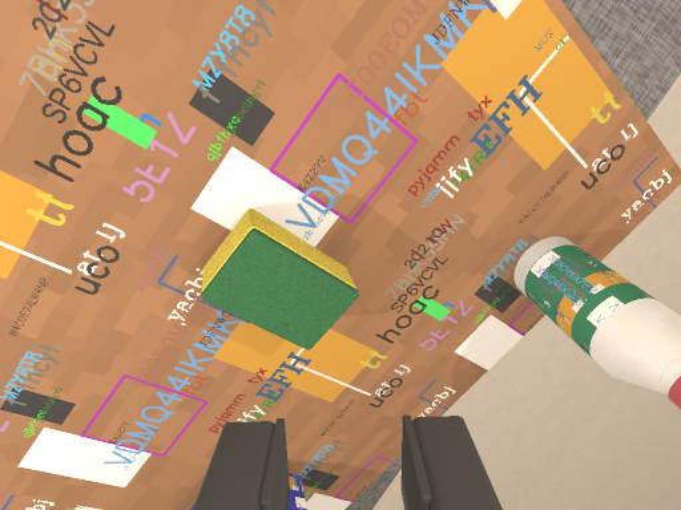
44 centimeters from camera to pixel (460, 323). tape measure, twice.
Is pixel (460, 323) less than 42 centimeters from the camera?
nope
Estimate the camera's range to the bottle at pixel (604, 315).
about 33 centimeters
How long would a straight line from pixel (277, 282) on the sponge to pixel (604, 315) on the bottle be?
about 25 centimeters
